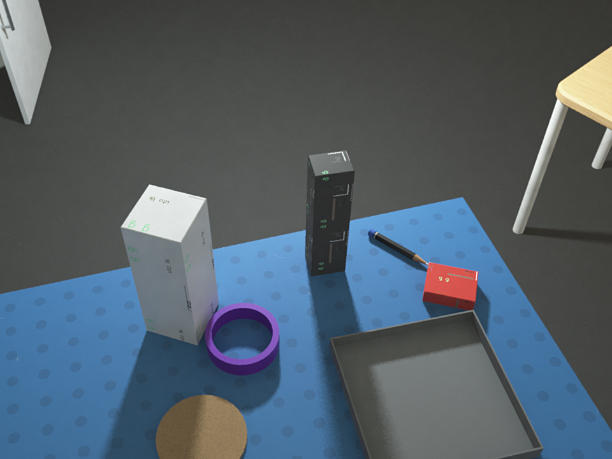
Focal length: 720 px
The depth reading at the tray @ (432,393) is 0.857 m.
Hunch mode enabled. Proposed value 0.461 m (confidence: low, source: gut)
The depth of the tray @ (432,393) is 0.857 m.
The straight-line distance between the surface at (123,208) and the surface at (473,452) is 1.383 m.
